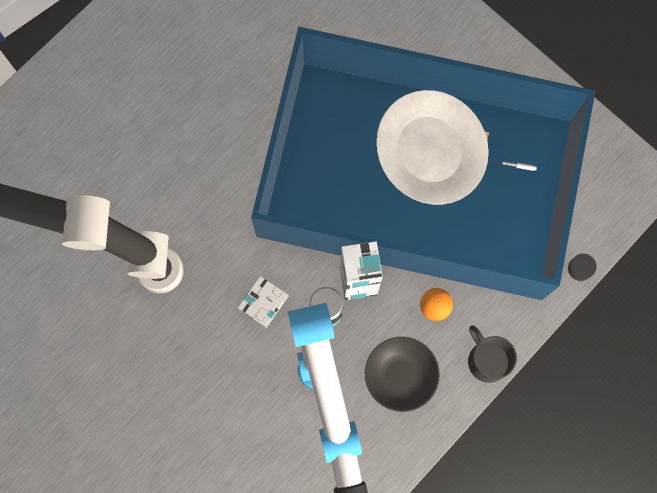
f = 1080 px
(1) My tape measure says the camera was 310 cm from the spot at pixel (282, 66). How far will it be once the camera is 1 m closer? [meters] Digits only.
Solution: 2.1
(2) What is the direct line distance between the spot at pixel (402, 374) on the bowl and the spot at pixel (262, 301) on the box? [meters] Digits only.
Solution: 0.43
